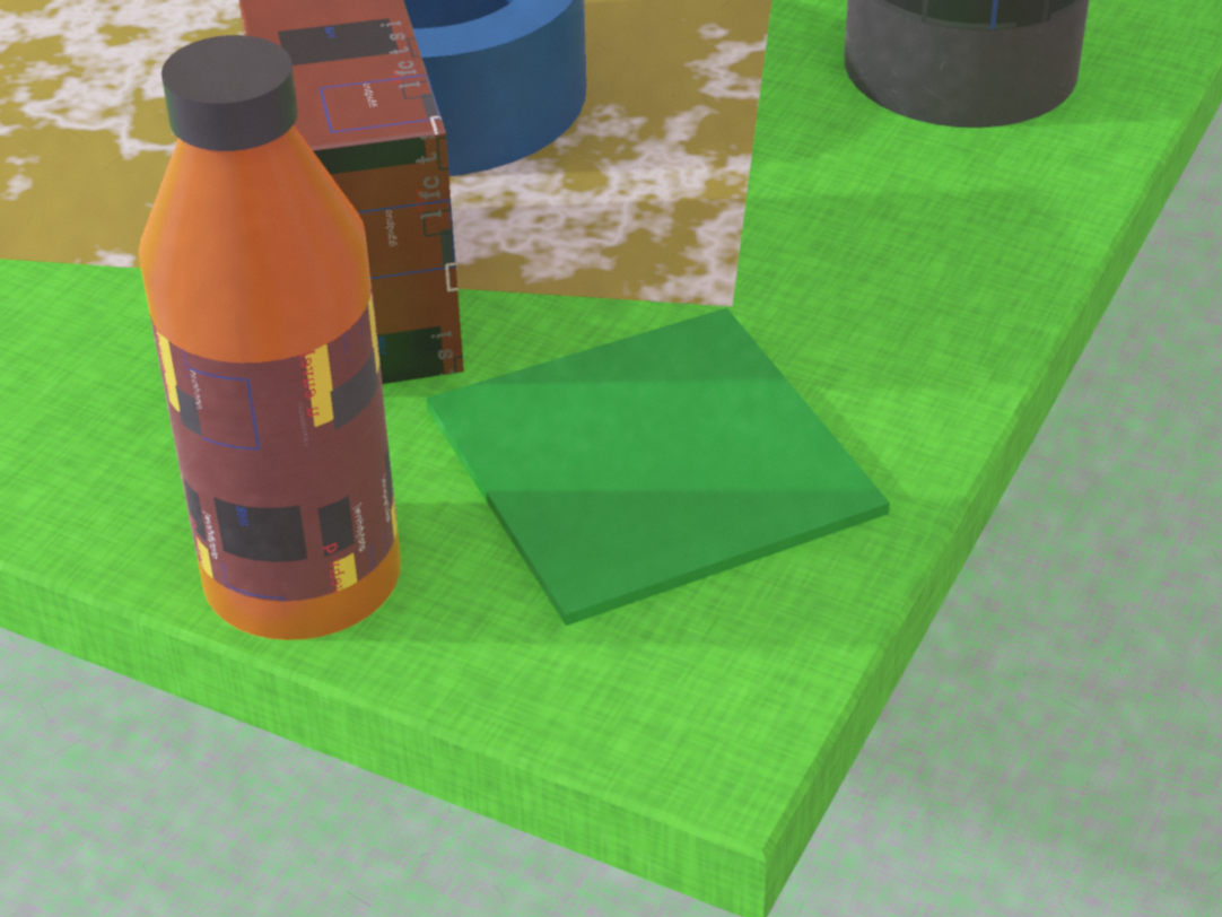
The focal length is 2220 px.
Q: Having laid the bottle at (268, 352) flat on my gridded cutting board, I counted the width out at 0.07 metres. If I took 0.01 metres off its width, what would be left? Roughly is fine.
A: 0.06 metres
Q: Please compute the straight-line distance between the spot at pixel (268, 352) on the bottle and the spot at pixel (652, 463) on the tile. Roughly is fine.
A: about 0.19 metres
